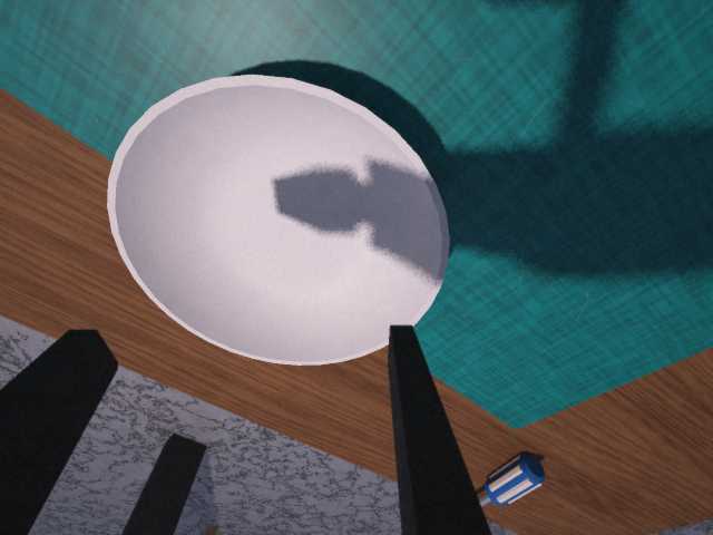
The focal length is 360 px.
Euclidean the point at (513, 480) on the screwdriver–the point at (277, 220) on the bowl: 28.7 cm.
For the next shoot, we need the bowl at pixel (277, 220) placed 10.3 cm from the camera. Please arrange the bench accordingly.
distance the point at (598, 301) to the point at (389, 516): 261.8 cm.
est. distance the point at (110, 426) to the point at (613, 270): 222.6 cm.
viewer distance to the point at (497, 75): 13.7 cm.
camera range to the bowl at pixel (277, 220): 17.4 cm.
